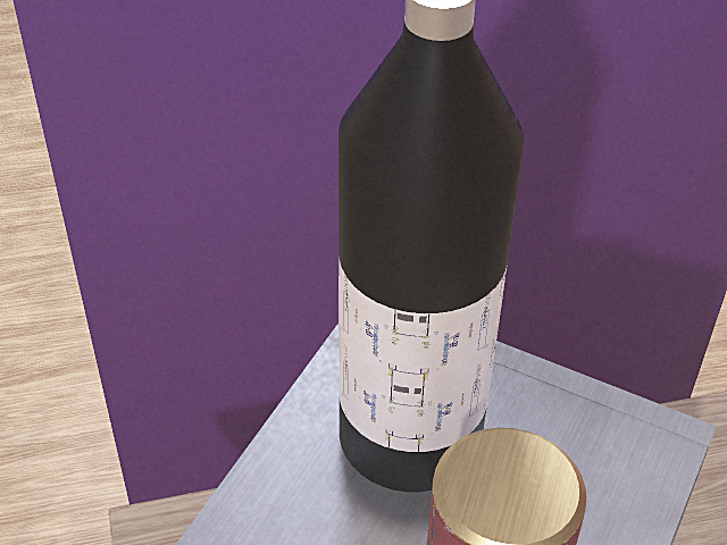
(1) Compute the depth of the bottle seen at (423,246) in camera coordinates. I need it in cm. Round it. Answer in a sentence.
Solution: In camera coordinates, the bottle seen at (423,246) has a depth of 54 cm.
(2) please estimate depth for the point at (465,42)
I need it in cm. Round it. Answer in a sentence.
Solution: The camera sees the point at (465,42) at a depth of 50 cm.
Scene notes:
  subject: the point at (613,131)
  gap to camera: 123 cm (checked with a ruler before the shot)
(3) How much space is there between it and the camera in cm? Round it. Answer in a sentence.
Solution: The camera is separated from the point at (613,131) by 123 cm.
